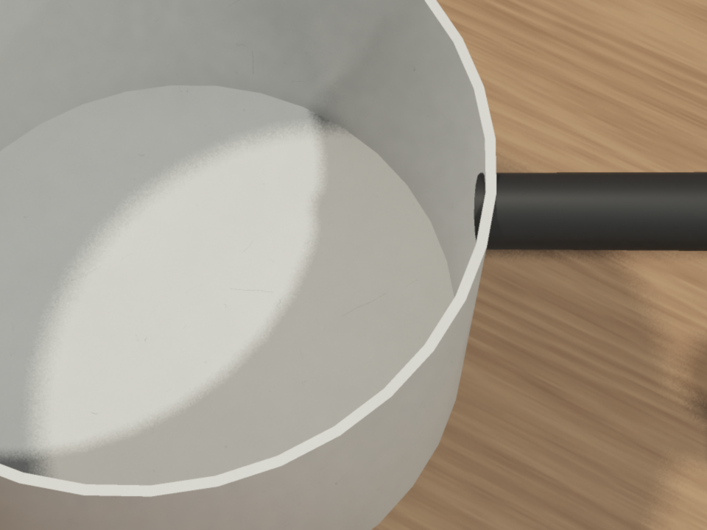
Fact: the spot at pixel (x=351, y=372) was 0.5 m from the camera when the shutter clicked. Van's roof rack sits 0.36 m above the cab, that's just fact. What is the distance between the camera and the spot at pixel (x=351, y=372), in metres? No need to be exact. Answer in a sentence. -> The scene depth at the spot at pixel (x=351, y=372) is 0.5 m.
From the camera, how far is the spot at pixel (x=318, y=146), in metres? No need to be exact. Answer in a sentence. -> In camera coordinates, the spot at pixel (x=318, y=146) has a depth of 0.53 m.
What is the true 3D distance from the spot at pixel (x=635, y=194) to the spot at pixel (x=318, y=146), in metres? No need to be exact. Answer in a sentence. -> The spot at pixel (x=635, y=194) and the spot at pixel (x=318, y=146) are 0.14 m apart.
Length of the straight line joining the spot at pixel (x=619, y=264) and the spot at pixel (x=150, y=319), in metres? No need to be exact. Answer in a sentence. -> The vector from the spot at pixel (x=619, y=264) to the spot at pixel (x=150, y=319) has a length of 0.13 m.
